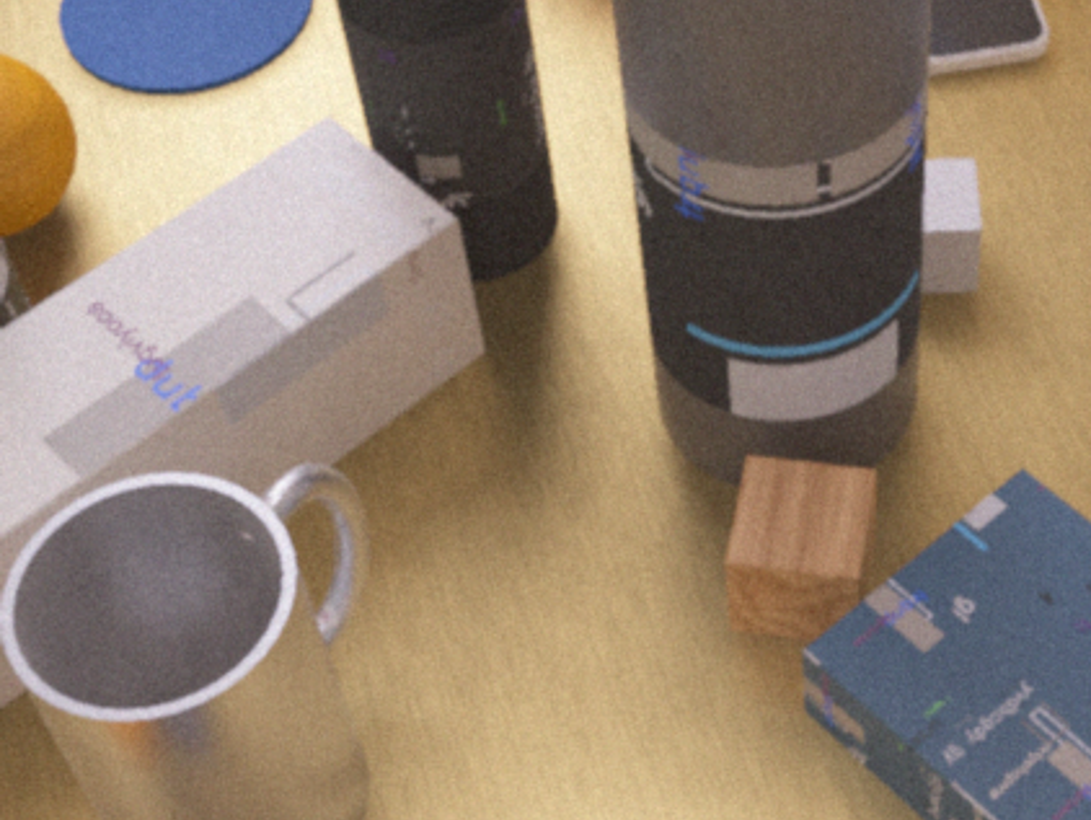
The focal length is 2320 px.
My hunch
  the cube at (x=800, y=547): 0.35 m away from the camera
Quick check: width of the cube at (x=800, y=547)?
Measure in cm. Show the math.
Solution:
Distance: about 69.4 cm
Edge pixels: (731, 542), (872, 558)
Apparent size = sqrt((872 - 731)^2 + (558 - 542)^2) = 142 px
Actual size = distance * apparent size / focal length = 69.4 * 142 / 2320 = 4.2 cm
